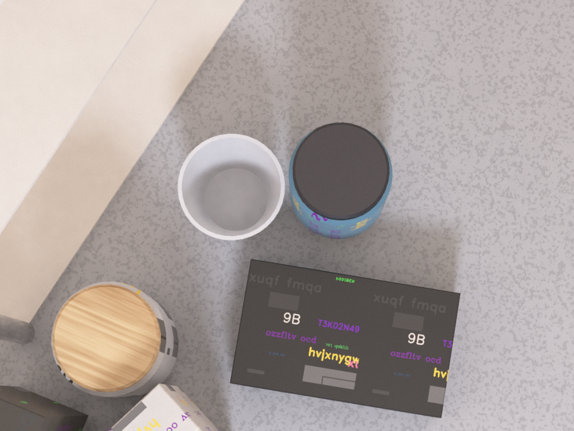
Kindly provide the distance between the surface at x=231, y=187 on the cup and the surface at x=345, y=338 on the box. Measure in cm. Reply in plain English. 16.1cm
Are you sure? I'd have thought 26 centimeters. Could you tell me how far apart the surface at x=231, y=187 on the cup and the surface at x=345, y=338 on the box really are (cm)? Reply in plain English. That's roughly 16.1cm.
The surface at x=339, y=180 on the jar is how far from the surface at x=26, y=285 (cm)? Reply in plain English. Around 28.2cm, point to point.
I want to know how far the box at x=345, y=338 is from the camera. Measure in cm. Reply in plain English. Roughly 125.6cm.
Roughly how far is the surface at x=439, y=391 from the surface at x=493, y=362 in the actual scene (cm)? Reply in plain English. It's about 7.7cm.
